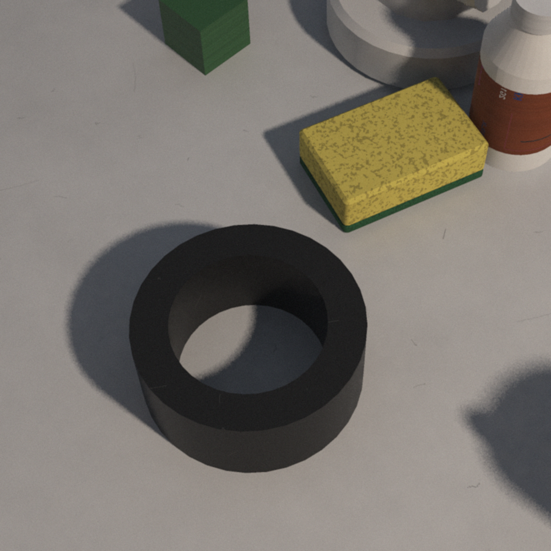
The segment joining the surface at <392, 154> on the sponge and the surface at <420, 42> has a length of 8 centimeters.
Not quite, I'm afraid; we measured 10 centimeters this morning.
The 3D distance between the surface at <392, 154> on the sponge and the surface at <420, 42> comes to 10 centimeters.
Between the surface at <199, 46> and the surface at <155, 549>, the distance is 38 centimeters.
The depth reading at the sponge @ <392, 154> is 78 centimeters.
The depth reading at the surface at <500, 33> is 74 centimeters.
